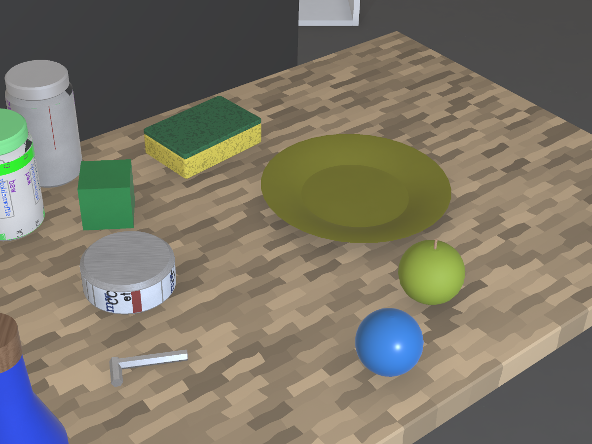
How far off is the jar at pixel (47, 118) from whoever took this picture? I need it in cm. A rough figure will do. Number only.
95
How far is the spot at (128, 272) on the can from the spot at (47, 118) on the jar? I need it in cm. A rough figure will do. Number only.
21
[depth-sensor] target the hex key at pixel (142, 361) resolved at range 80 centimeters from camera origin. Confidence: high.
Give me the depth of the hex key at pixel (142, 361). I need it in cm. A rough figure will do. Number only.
80
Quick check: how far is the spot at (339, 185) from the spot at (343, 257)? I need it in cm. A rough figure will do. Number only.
12
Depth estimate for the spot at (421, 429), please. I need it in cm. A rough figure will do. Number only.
78
